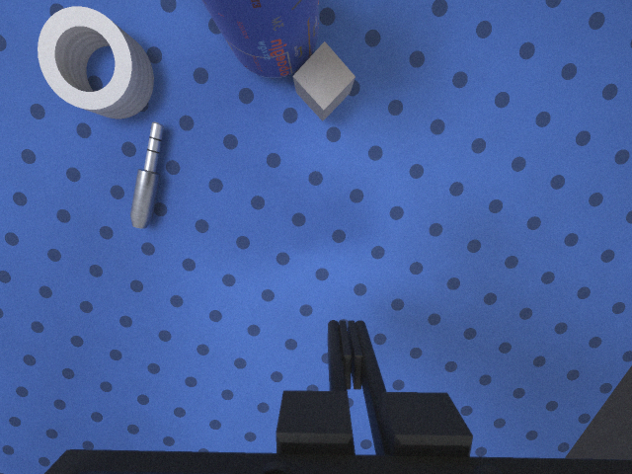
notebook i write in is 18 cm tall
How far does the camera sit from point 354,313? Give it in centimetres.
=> 18 cm.
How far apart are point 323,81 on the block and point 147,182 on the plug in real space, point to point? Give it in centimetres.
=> 12 cm.
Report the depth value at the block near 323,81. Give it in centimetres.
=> 13 cm.
